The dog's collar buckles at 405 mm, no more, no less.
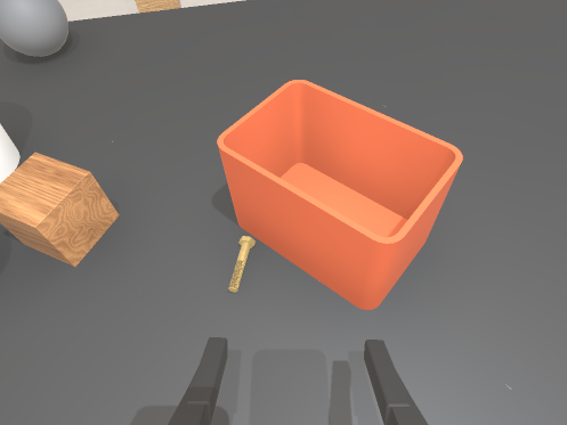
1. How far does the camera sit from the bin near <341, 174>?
235 mm
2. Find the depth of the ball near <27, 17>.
313 mm
